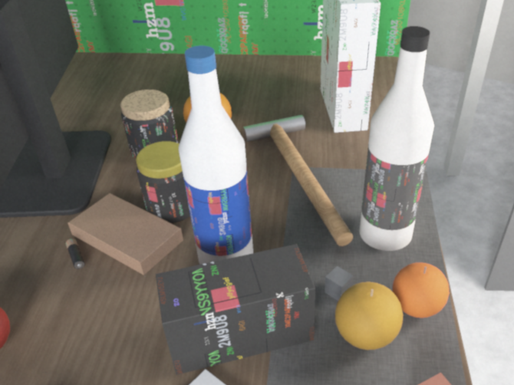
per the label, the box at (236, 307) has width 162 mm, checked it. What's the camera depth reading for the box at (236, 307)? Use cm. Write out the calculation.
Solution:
Real size = 16.2 cm (from the question)
Edge pixels: (163, 325), (314, 287)
Size in pixels = √((314 − 163)² + (325 − 287)²) = 156 px
Focal length ≈ 540 px
Depth = focal length × real size ÷ size in pixels = 540 × 16.2 ÷ 156 = 56.1 cm
